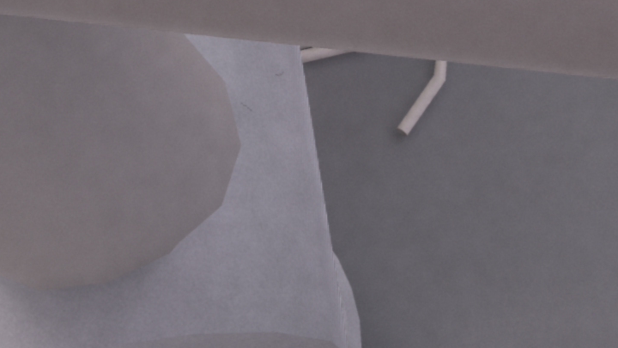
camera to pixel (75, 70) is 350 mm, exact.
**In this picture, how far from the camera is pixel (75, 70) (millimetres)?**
According to the information above, 350 mm.

